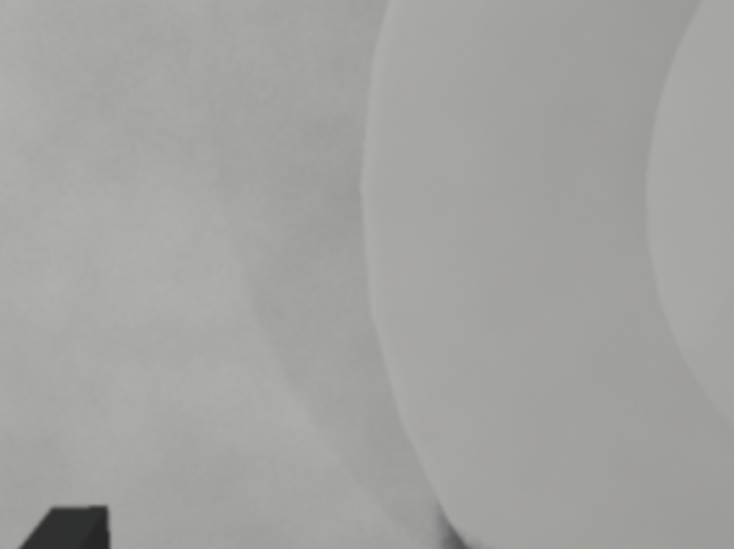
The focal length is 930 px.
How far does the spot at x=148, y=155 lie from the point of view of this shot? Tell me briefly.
Around 175 millimeters.
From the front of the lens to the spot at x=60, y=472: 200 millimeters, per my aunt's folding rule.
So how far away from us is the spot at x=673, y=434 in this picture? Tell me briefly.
183 millimeters.
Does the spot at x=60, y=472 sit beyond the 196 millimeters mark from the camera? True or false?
true
